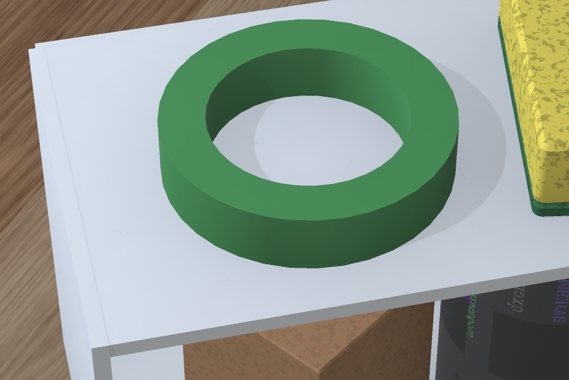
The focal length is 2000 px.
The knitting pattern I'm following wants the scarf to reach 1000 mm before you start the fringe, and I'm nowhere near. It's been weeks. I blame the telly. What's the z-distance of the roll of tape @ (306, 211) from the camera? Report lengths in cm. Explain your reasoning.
True size ≈ 10.8 cm
Edge pixels: (159, 143), (457, 143)
Size in the image = 457 − 159 = 298 px
Depth = focal length × true size ÷ size in the image = 2000 × 10.8 ÷ 298 = 72.5 cm
